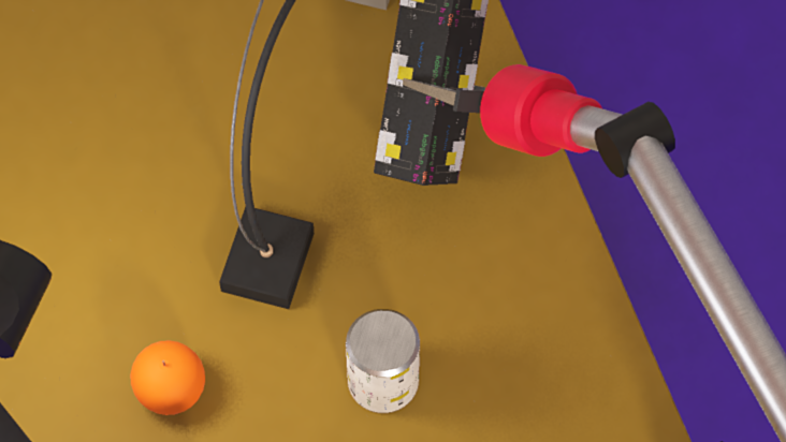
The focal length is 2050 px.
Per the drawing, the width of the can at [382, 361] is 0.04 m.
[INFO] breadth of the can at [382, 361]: 0.04 m
